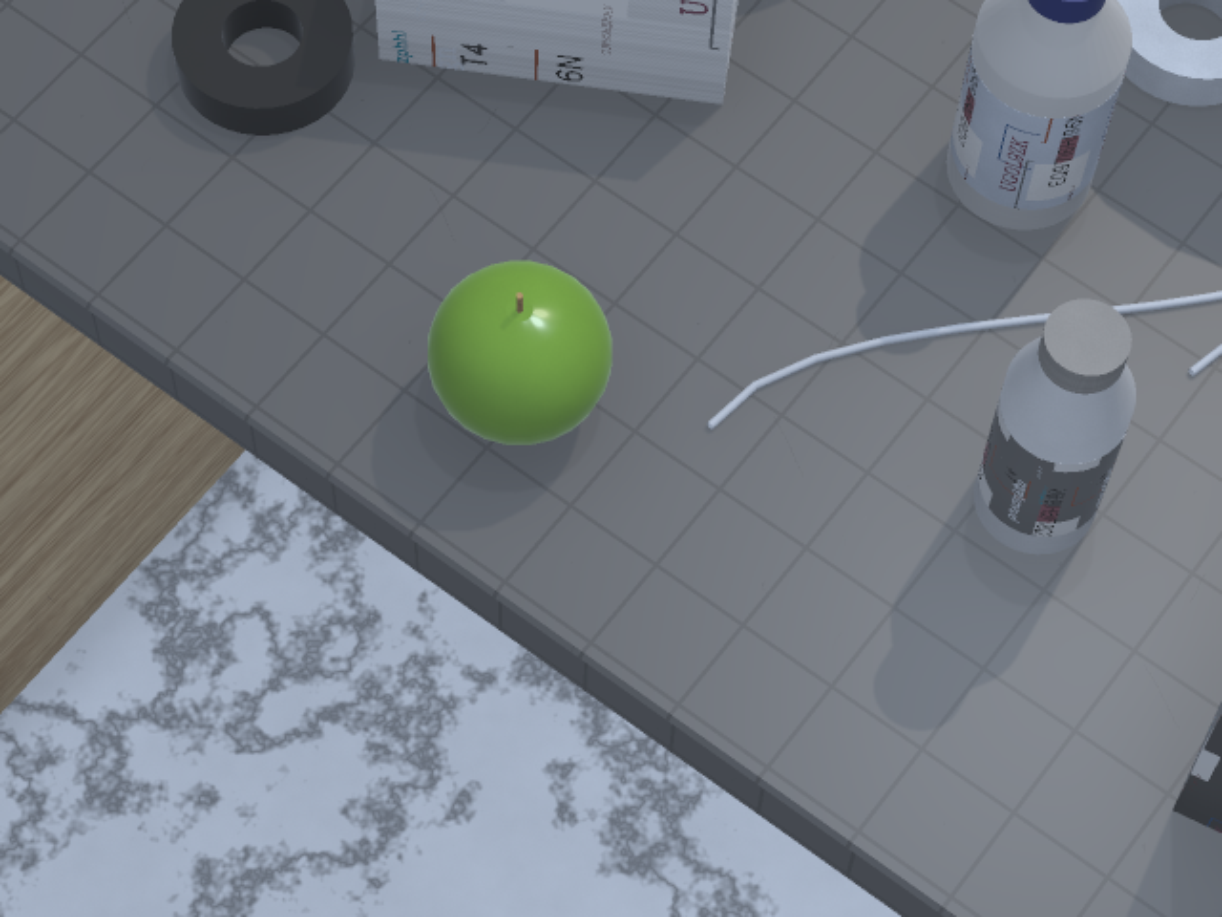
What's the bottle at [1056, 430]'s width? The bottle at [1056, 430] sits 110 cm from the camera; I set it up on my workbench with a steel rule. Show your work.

Depth = 110.0 cm (given)
Edges: (997, 405), (1119, 446)
Size in the image = √((1119 - 997)² + (446 - 405)²) = 129 px
Focal length ≈ 3090 px
Physical size = depth × size in the image / focal length = 110.0 × 129 / 3090 = 4.6 cm
